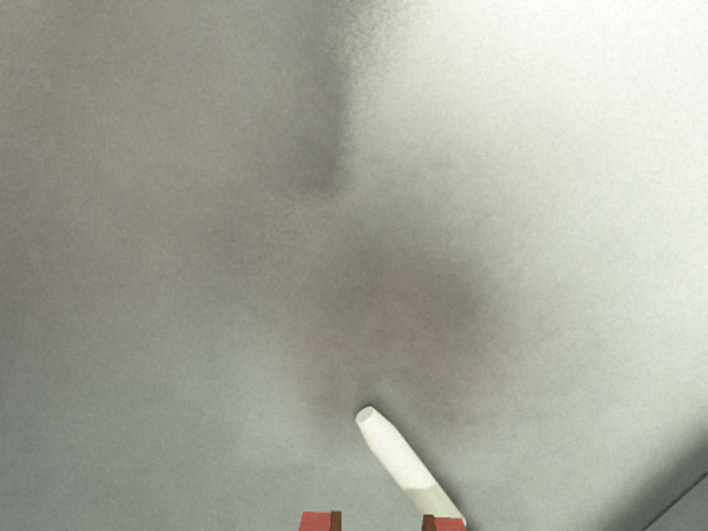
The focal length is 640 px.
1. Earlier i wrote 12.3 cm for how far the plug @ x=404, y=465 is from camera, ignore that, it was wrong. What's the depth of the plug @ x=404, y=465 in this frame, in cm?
14.3
